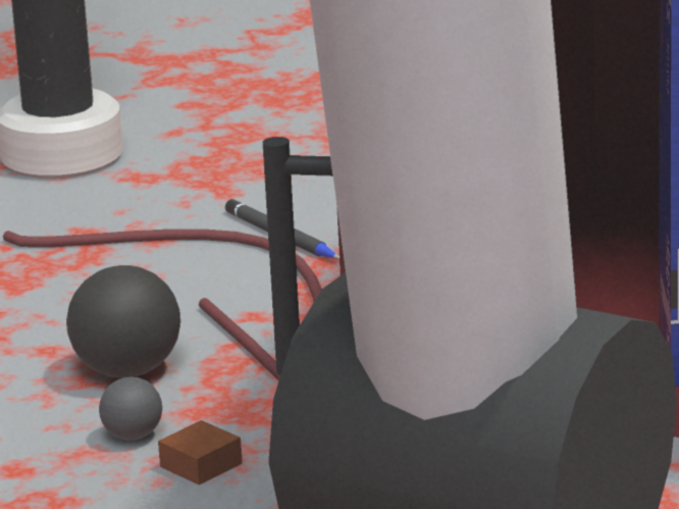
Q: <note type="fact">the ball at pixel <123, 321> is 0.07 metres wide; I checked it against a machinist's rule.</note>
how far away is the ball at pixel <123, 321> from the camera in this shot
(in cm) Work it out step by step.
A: True size ~ 7.0 cm (from the question)
Edge pixels: (66, 321), (179, 321)
Apparent size = 179 - 66 = 113 px
Focal length ~ 2610 px
Depth = focal length * true size / apparent size = 2610 * 7.0 / 113 = 161.7 cm
